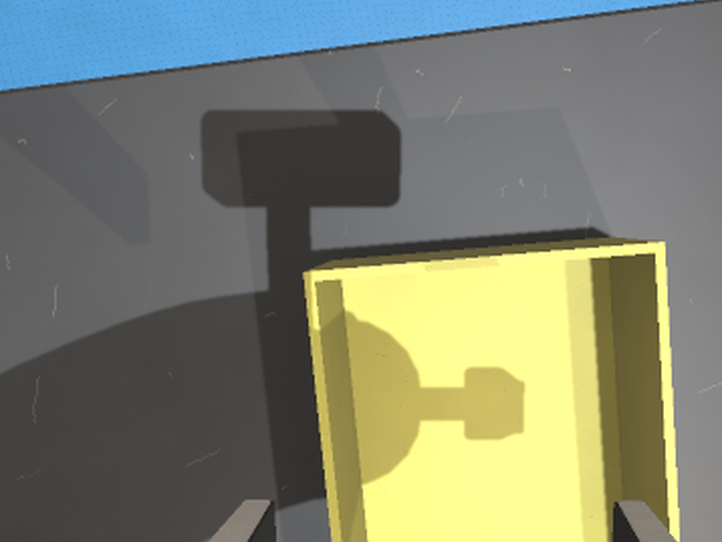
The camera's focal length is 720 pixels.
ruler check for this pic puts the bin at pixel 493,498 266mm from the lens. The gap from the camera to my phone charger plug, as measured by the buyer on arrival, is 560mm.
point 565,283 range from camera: 258mm.
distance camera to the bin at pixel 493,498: 266mm.
